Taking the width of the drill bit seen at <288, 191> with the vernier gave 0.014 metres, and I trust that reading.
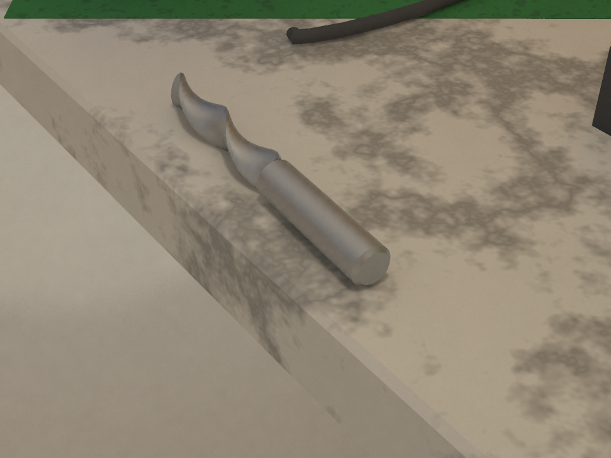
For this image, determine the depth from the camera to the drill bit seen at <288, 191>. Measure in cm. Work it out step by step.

Physical span ≈ 1.4 cm (given)
Edge pixels: (261, 194), (290, 164)
Span in the image = √((290 - 261)² + (194 - 164)²) = 42 px
Focal length ≈ 970 px
Distance from the camera = focal length · physical span / span in the image = 970 · 1.4 / 42 = 32.3 cm
